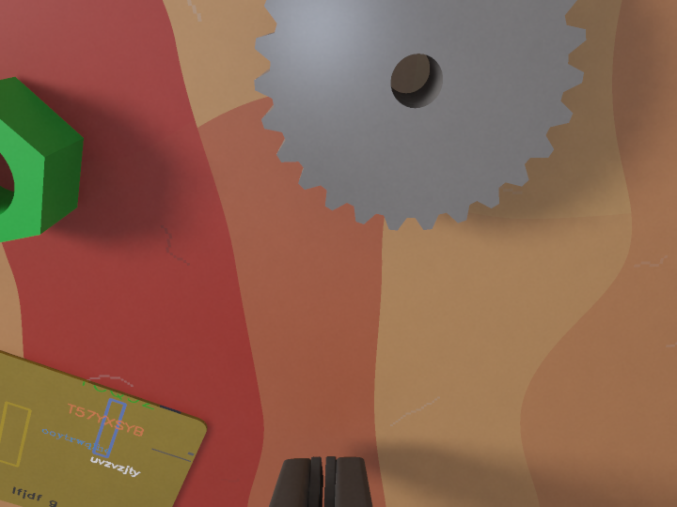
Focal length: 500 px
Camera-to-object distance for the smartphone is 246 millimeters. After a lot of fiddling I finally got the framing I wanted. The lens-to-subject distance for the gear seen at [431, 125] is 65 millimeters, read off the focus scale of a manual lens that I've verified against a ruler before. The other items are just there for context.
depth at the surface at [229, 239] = 87 millimeters
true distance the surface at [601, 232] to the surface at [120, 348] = 91 millimeters
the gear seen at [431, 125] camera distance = 65 millimeters
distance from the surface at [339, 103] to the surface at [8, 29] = 51 millimeters
